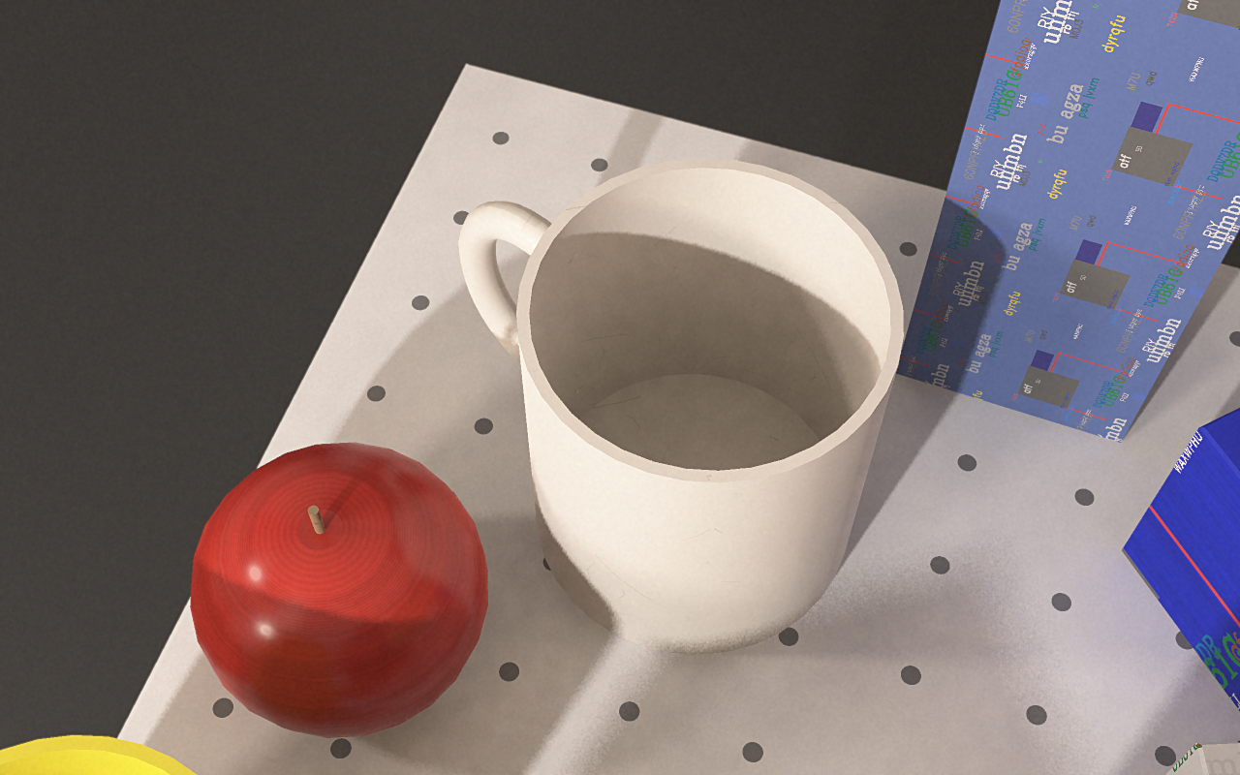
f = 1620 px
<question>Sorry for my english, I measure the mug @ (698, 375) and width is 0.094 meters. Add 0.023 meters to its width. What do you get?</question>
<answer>Going by the figure you gave, it's 0.117 meters.</answer>
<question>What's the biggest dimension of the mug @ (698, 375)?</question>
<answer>0.133 meters end to end.</answer>
